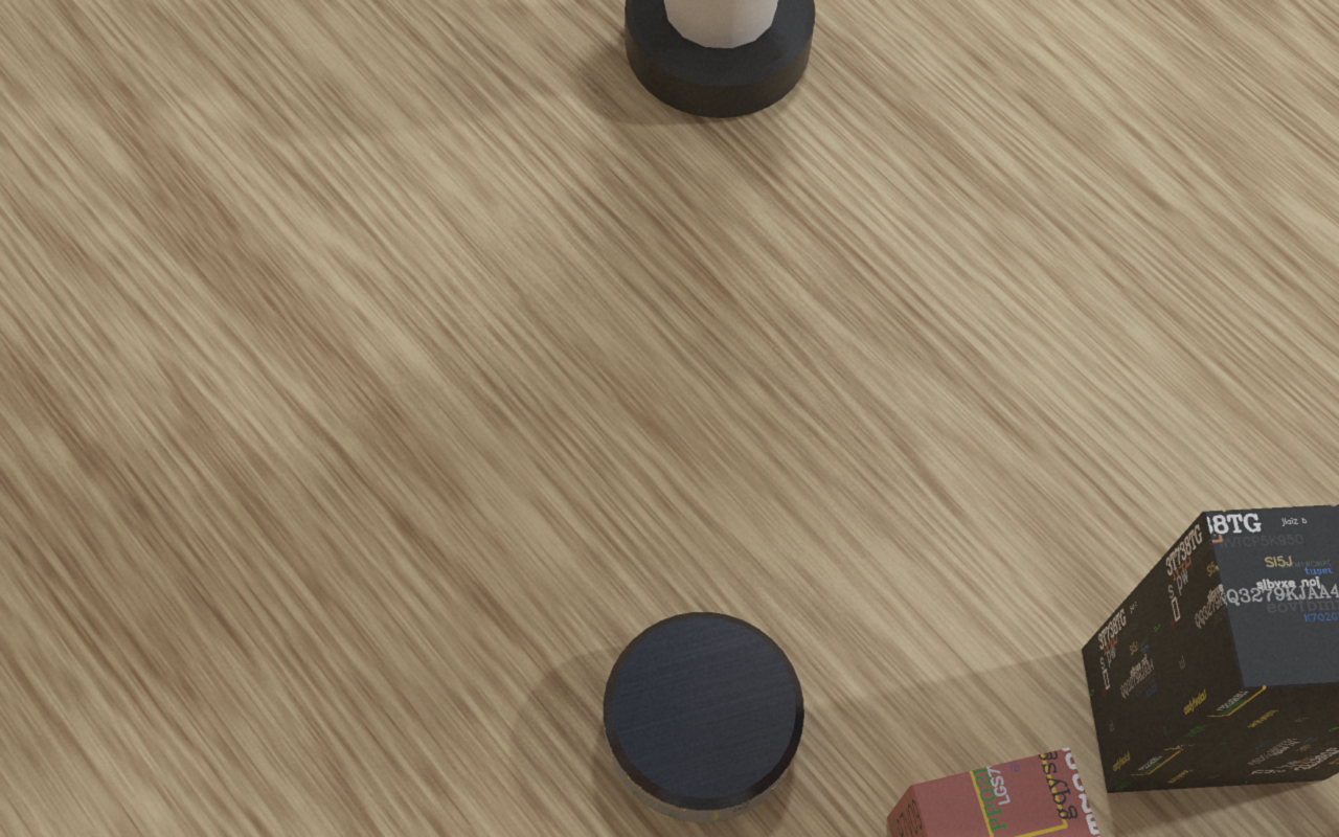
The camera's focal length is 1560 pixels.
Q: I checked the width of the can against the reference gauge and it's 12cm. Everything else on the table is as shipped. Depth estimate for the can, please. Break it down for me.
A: True size ≈ 12.0 cm (given)
Opposite edges: (603, 717), (803, 717)
Apparent size = 803 - 603 = 200 px
Distance = focal length · true size / apparent size = 1560 · 12.0 / 200 = 93.6 cm
